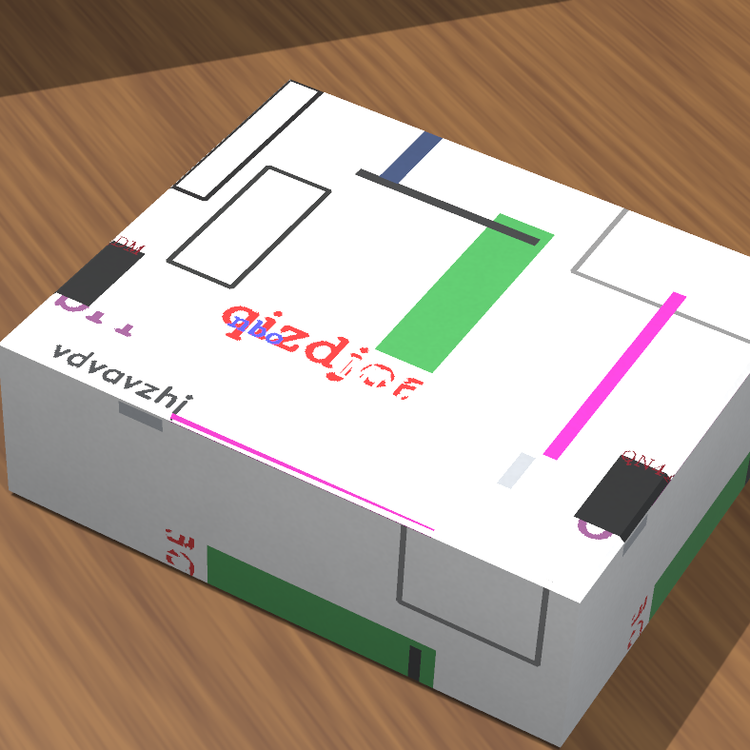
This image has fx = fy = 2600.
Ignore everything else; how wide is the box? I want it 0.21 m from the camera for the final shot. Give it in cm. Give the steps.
Distance ≈ 38.4 cm
Opposite edges: (107, 244), (714, 527)
Apparent size = √((714 − 107)² + (527 − 244)²) = 670 px
Actual size = distance × apparent size ÷ focal length = 38.4 × 670 ÷ 2600 = 9.9 cm
